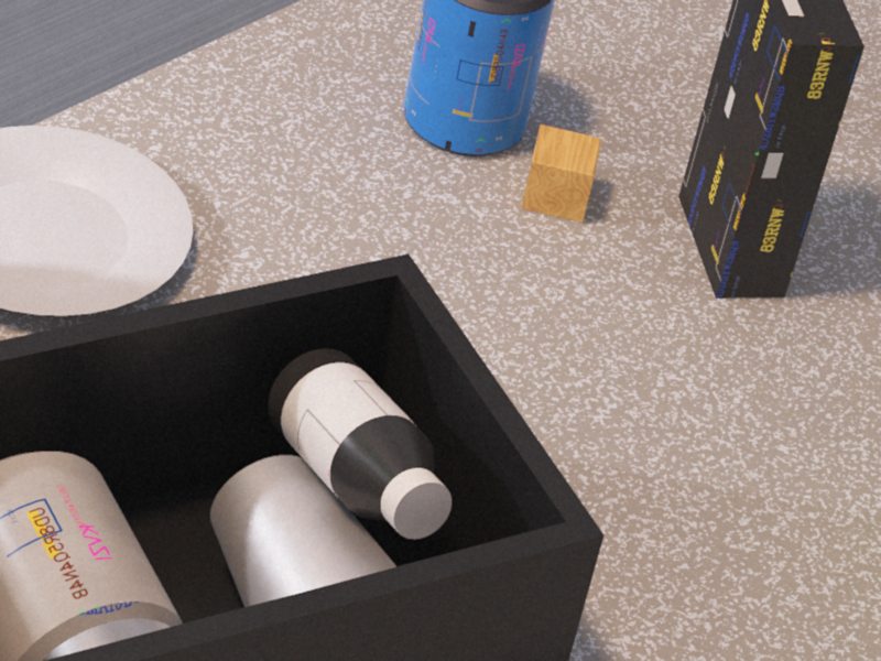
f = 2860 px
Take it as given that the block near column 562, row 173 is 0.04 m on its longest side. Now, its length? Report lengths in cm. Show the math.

Physical size = 4.0 cm (your figure)
So the length is 4.0 cm.
